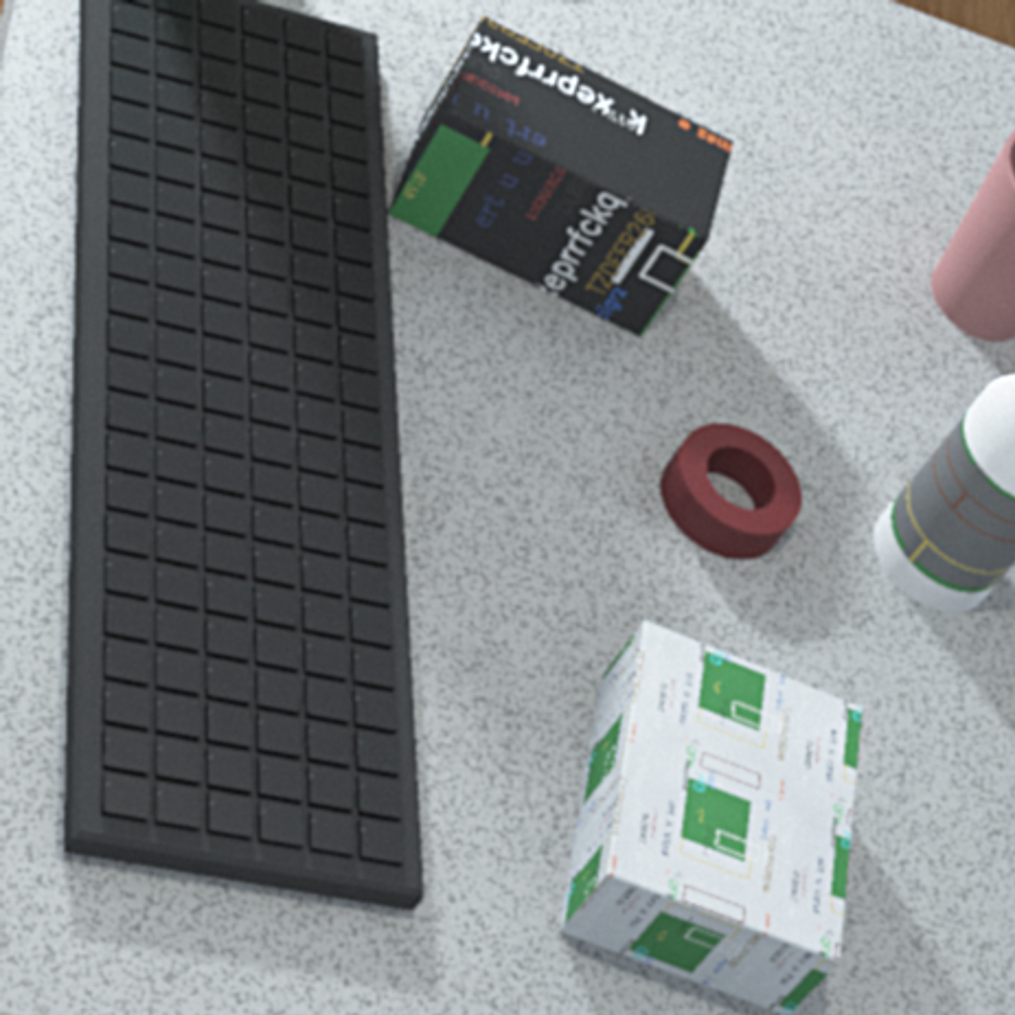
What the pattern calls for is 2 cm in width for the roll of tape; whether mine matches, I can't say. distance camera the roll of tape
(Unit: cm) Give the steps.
Actual size ≈ 5.6 cm
Edges: (676, 450), (784, 532)
Size in the image = sqrt((784 - 676)^2 + (532 - 450)^2) = 136 px
Focal length ≈ 3490 px
Depth = focal length * actual size / size in the image = 3490 * 5.6 / 136 = 143.7 cm
